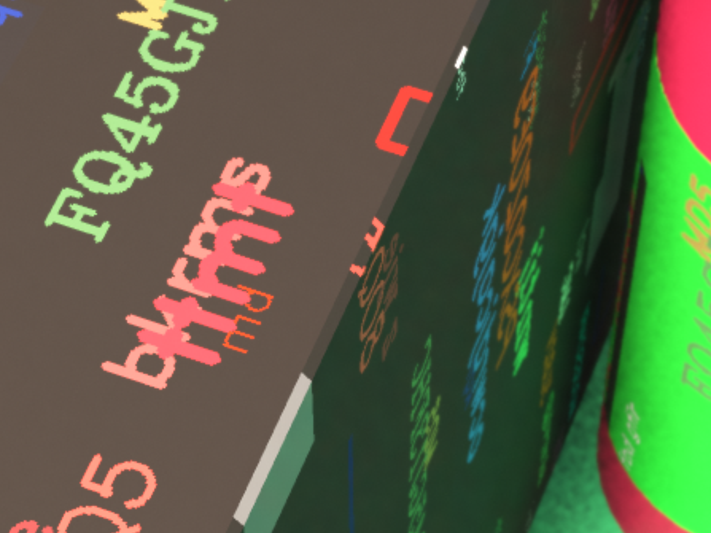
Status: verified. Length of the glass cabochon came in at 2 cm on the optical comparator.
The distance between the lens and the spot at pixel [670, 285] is 30 cm.
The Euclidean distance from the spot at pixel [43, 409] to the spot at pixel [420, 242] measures 4 cm.
